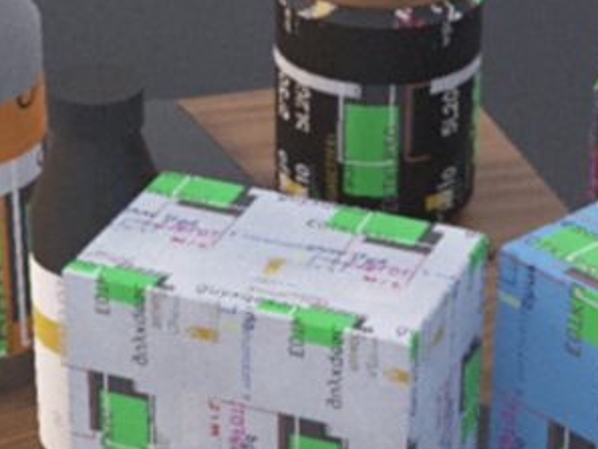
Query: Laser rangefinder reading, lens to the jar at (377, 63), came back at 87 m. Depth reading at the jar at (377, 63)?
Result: It looks closer to 87 cm, so I'd double-check that 87 m.
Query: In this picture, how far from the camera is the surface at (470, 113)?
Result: ~91 cm
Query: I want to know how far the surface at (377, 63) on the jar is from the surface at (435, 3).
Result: ~3 cm
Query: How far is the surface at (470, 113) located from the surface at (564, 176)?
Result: ~169 cm
